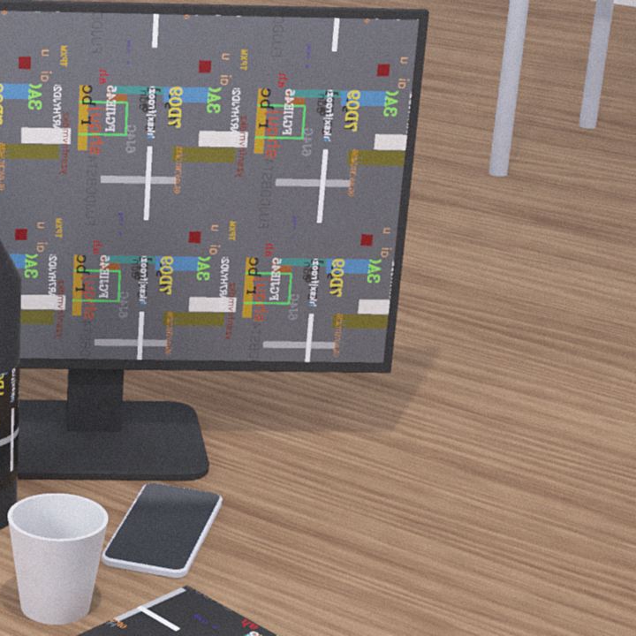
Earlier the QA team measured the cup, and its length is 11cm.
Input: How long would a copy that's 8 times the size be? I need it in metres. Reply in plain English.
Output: It works out to 0.88 m.
